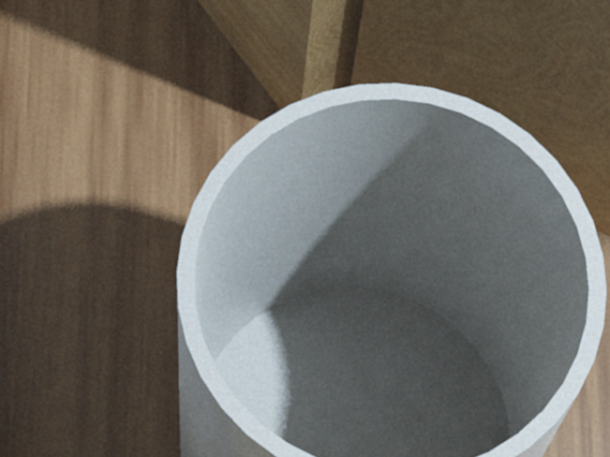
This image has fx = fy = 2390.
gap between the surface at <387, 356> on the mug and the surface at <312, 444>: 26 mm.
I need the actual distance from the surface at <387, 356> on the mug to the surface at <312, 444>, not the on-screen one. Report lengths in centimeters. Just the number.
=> 2.6
